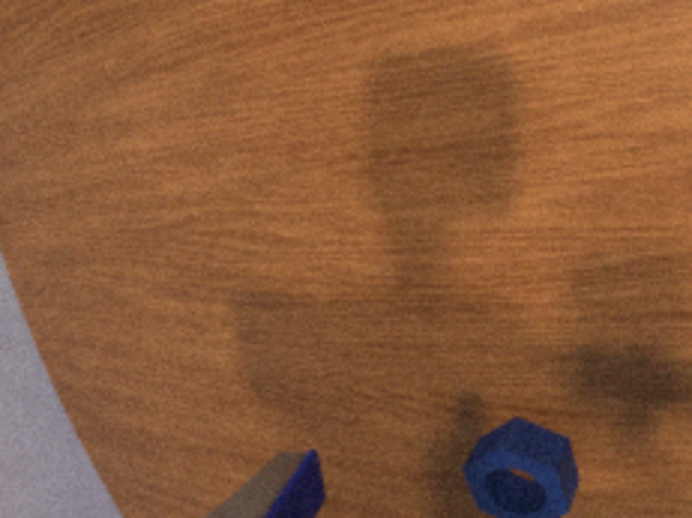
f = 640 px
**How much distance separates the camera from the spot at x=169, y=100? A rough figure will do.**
Approximately 11 inches.

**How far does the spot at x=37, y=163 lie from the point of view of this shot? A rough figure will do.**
Approximately 14 inches.

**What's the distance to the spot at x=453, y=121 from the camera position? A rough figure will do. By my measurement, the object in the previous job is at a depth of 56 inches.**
Approximately 8 inches.

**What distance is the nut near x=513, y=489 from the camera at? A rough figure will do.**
Approximately 10 inches.

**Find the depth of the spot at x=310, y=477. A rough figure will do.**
Approximately 4 inches.

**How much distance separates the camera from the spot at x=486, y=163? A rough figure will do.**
Approximately 8 inches.

